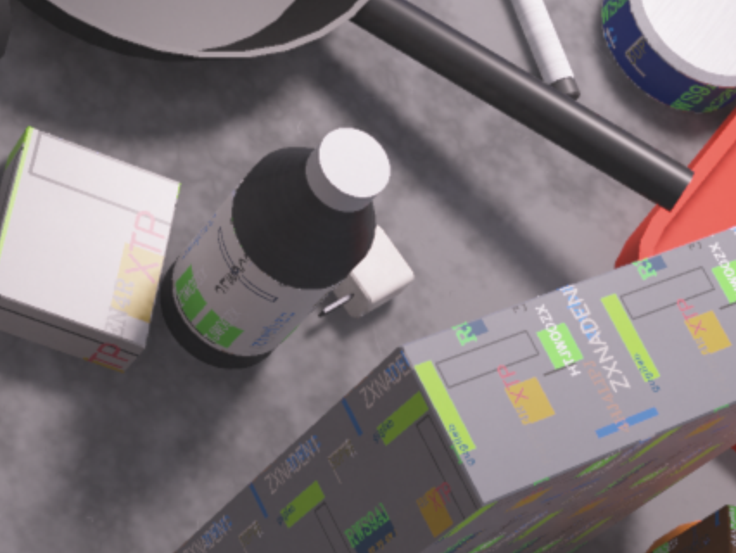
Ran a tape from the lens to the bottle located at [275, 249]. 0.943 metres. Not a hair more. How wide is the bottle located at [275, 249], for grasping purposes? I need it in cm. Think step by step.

Distance = 94.3 cm (from the question)
Endpoints: (230, 195), (329, 294)
Apparent size = sqrt((329 - 230)**2 + (294 - 195)**2) = 140 px
Focal length ~ 2410 px
Actual size = distance * apparent size / focal length = 94.3 * 140 / 2410 = 5.5 cm
